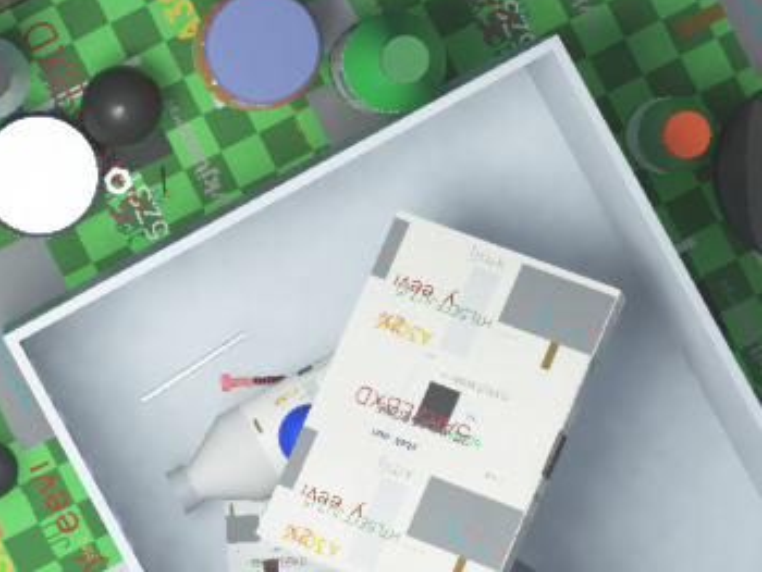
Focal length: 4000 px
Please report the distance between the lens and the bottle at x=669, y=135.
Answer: 260 cm.
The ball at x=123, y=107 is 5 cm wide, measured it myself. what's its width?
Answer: 5 cm.
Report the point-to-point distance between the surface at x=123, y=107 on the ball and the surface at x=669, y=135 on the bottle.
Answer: 33 cm.
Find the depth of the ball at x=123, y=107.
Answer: 241 cm.
